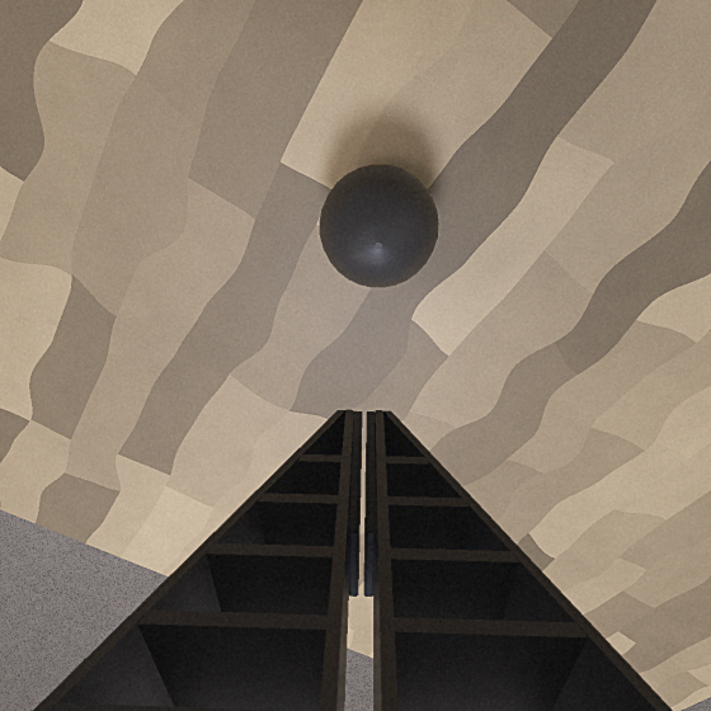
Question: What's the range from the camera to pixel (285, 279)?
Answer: Approximately 233 mm.

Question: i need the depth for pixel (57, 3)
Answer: Approximately 181 mm.

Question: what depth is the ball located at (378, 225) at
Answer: Approximately 170 mm.

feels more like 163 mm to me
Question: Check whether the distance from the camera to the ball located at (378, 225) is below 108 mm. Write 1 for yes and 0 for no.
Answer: 0

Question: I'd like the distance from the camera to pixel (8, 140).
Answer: Approximately 206 mm.

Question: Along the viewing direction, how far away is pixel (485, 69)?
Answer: Approximately 185 mm.

